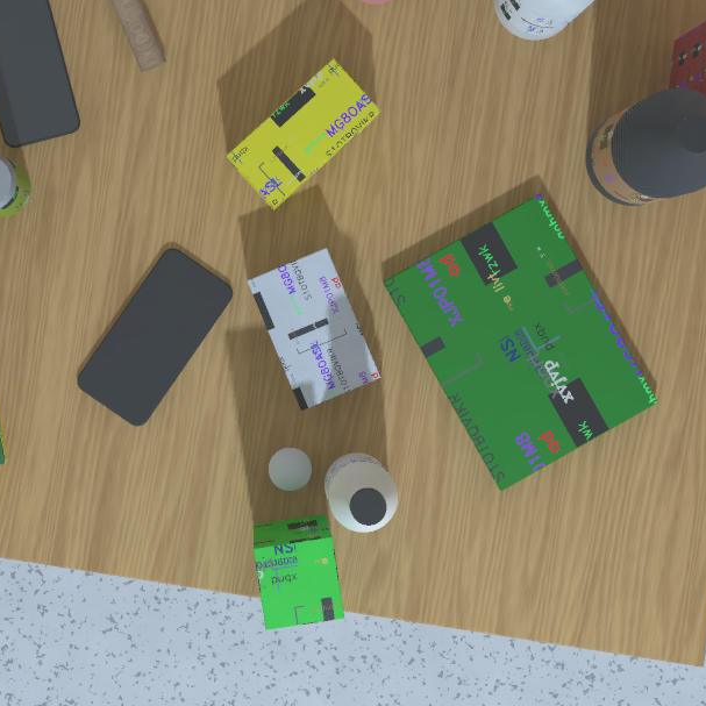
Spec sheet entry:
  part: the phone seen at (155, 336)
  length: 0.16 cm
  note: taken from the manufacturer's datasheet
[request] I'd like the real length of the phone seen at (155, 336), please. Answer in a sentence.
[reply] I think there's been a mix-up: it looks like 0.16m, not 0.16 cm.
